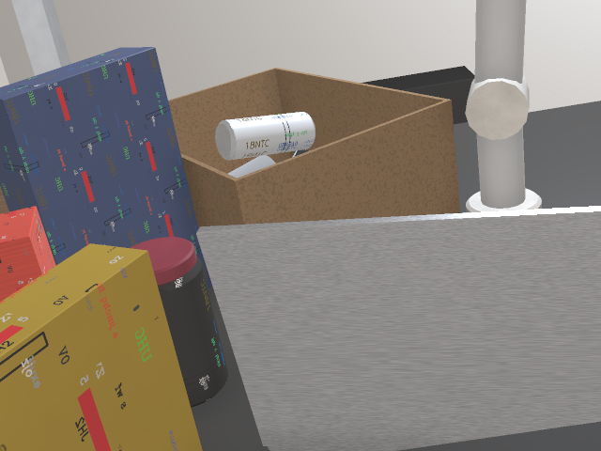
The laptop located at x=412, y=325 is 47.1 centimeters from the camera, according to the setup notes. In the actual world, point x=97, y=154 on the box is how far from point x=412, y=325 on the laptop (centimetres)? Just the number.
35.8
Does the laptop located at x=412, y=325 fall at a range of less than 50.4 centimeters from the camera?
Yes
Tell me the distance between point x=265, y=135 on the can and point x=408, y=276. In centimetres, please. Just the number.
47.8
